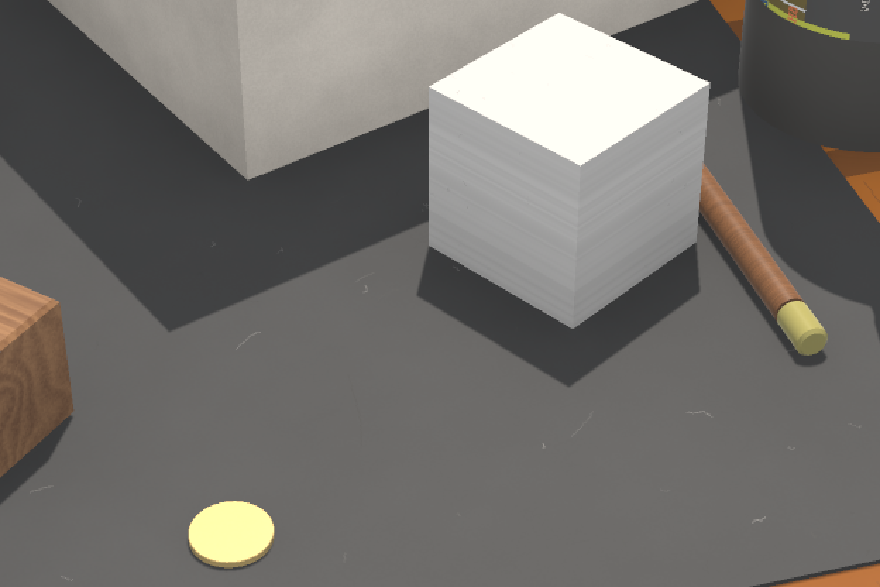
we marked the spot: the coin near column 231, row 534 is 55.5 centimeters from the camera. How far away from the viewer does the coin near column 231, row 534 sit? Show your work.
Distance = 55.5 cm, as given
No estimate is needed, so the answer is 55.5 cm.
